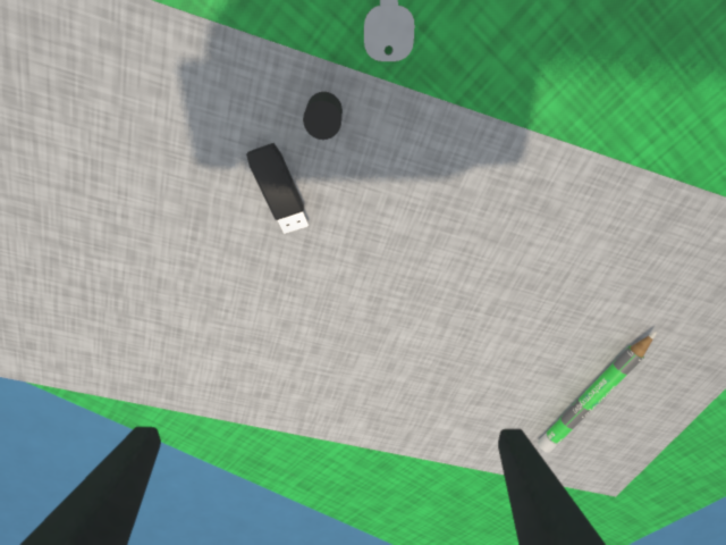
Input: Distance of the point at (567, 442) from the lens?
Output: 36 cm.
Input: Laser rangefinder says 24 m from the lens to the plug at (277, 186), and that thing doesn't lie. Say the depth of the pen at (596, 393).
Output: 31.9 cm.
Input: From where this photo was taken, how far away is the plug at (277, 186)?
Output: 24 m can't be right. It looks like about 23.8 cm.
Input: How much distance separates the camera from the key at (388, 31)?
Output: 20.5 cm.
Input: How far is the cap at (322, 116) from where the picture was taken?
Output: 20.8 cm.
